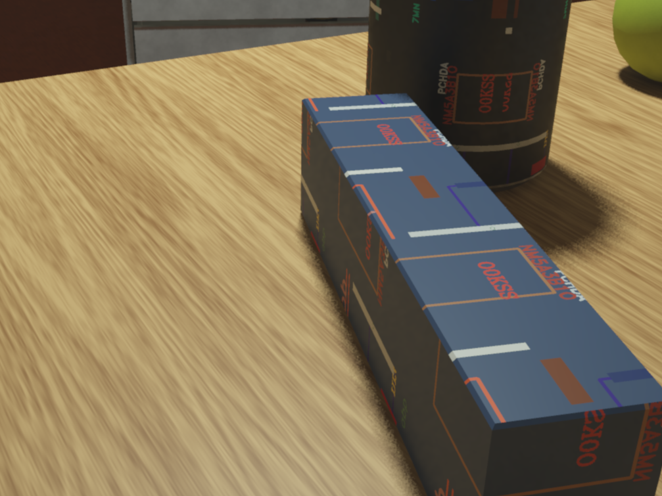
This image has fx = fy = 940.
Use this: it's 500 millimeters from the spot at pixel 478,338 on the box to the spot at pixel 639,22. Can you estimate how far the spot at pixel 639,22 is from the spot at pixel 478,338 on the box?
500 millimeters

